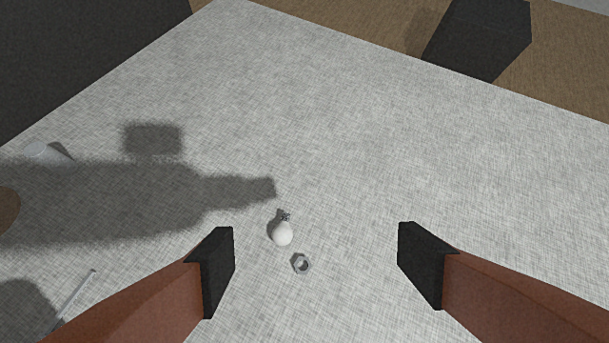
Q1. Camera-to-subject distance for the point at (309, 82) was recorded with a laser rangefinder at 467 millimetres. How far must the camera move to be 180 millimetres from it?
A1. It works out to 287 millimetres.

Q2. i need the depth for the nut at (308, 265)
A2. Depth: 287 millimetres.

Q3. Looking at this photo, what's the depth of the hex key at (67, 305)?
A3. It's 254 millimetres away.

